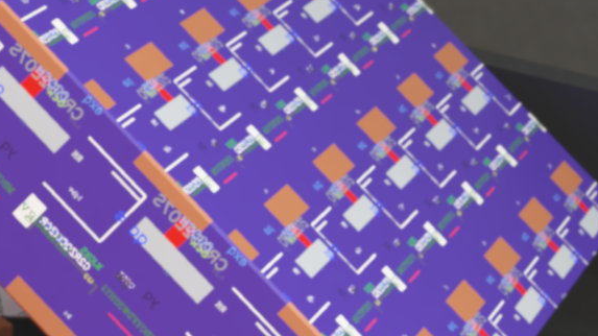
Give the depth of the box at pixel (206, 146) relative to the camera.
96.5 cm
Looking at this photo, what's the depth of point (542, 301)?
107.4 cm
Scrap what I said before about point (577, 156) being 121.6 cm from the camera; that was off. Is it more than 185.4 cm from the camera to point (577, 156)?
no
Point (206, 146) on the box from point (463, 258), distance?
11.5 cm
